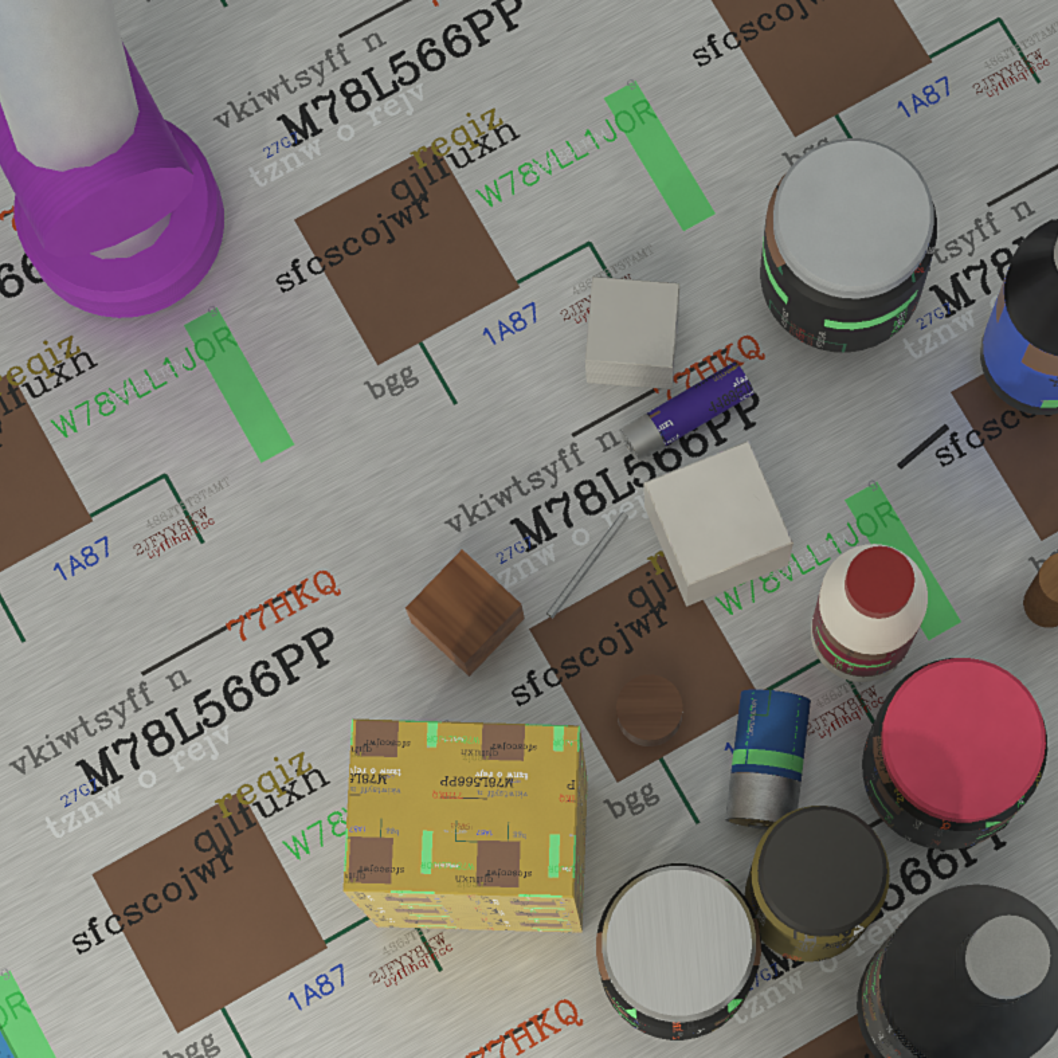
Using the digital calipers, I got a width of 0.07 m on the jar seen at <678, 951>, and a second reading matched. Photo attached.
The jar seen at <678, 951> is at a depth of 1.36 m.
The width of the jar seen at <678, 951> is 0.07 m.
